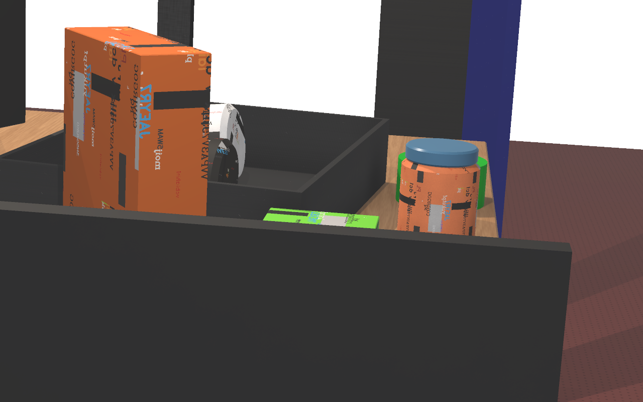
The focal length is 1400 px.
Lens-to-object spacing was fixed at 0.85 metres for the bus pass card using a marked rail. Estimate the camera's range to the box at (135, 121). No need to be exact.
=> 1.1 metres
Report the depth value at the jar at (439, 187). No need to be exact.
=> 1.33 metres
